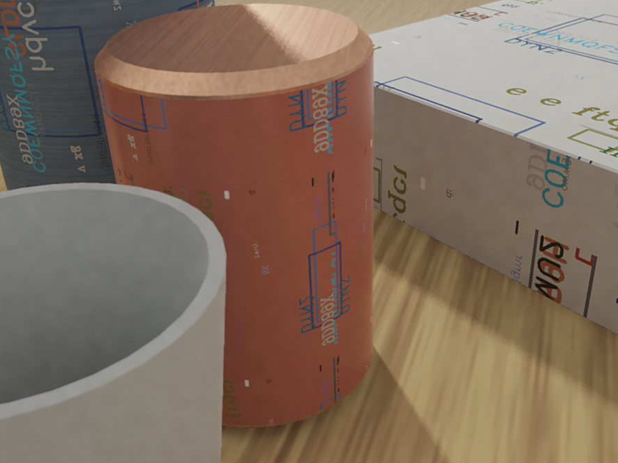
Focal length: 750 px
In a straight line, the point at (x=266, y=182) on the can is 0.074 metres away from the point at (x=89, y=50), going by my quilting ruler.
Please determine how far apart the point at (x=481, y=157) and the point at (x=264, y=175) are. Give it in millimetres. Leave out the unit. 100
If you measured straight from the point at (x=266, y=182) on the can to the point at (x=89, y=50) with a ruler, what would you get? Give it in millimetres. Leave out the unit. 74
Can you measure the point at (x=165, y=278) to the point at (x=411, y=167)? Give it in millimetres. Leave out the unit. 139
